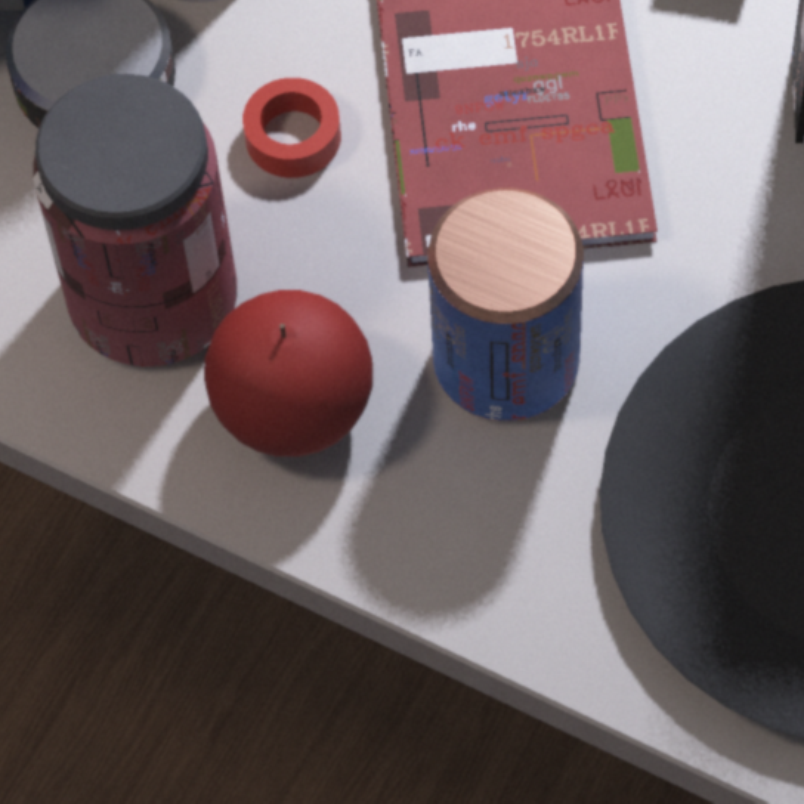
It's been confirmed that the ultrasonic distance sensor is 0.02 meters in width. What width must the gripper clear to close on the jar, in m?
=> 0.08 m
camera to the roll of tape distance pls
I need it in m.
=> 1.62 m
